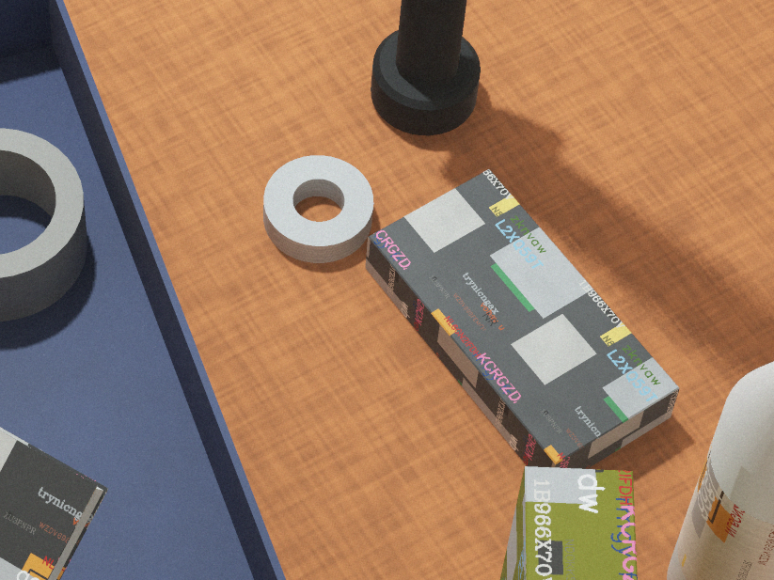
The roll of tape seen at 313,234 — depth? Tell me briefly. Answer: Estimated at 1.48 m.
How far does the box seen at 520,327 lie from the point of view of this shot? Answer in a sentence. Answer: It's about 1.43 m away.
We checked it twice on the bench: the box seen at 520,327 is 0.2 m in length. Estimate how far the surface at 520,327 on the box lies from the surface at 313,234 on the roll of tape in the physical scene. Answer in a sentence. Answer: It comes to 0.15 m.
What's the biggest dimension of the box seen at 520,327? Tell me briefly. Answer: Based on your figure, 0.2 m.
